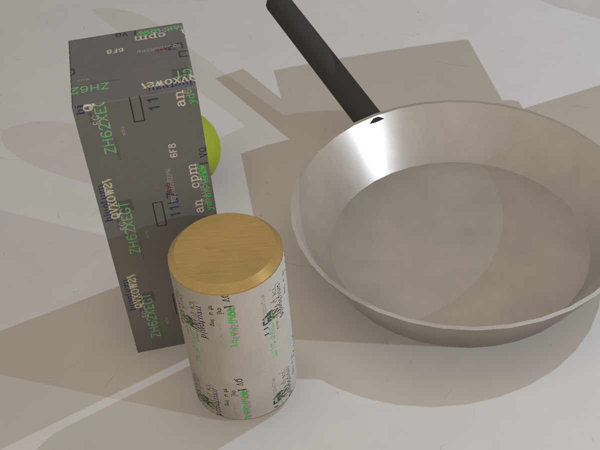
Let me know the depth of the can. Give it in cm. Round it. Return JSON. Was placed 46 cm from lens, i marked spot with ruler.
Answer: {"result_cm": 46}
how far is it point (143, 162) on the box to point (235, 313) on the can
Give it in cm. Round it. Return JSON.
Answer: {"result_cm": 9}
